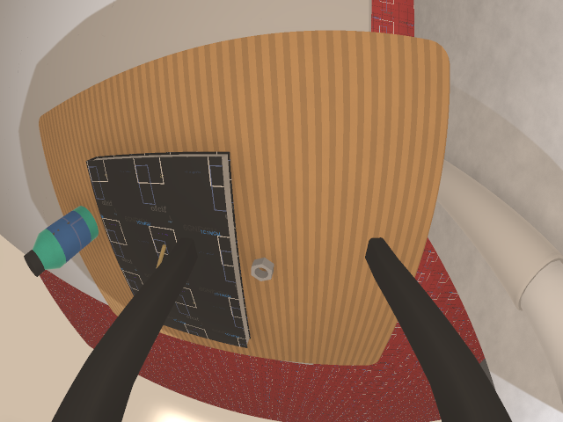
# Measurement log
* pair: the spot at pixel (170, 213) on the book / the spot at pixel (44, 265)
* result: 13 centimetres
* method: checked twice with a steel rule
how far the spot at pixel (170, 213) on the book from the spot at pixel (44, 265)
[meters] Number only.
0.13
